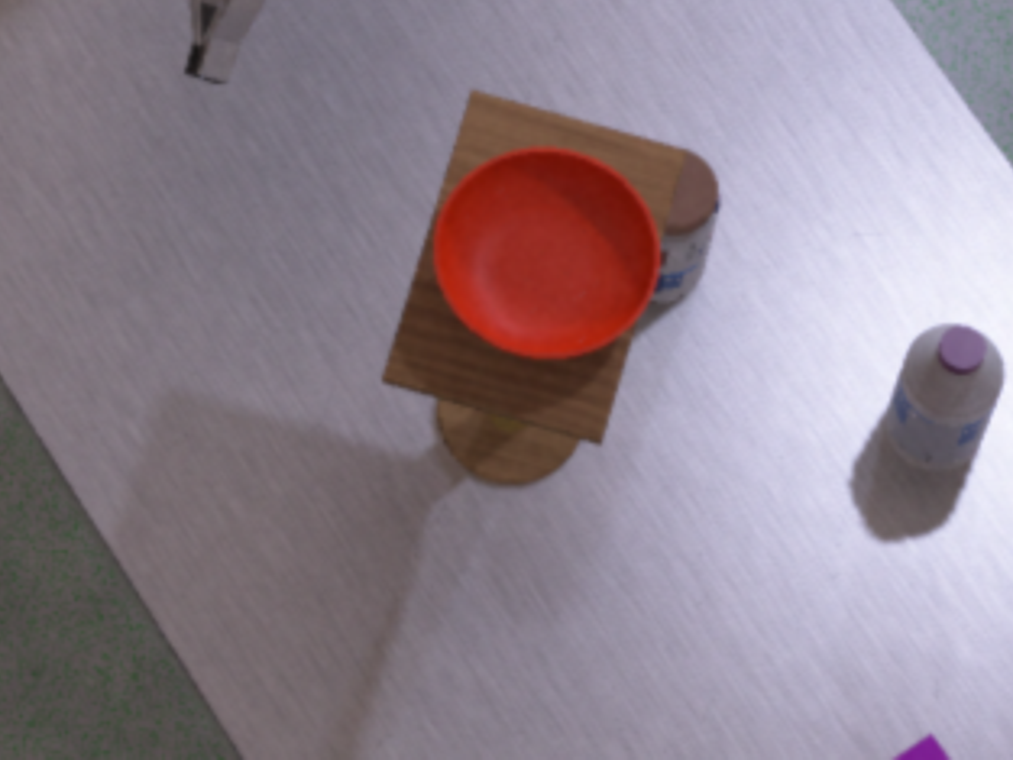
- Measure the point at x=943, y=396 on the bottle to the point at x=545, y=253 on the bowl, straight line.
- ~0.32 meters.
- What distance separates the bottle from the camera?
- ~3.64 meters.
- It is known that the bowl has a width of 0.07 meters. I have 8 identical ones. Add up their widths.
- 0.56 meters.
